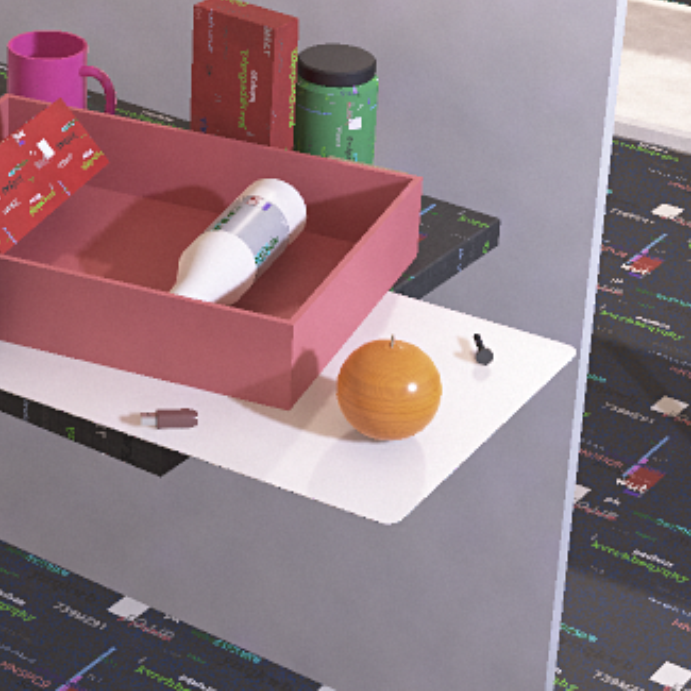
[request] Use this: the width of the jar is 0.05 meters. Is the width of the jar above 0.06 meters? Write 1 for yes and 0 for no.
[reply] 0
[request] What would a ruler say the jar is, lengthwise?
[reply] Roughly 0.07 meters
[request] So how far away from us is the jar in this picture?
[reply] Roughly 1.63 meters
